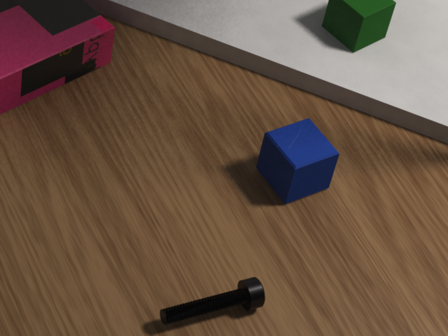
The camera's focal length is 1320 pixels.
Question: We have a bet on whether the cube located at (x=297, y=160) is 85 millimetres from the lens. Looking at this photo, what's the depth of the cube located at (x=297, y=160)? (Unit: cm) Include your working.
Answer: True span ~ 4.3 cm
Endpoints: (261, 173), (333, 146)
Apparent span = sqrt((333 - 261)**2 + (173 - 146)**2) = 77 px
Distance from the camera = focal length * true span / apparent span = 1320 * 4.3 / 77 = 73.7 cm
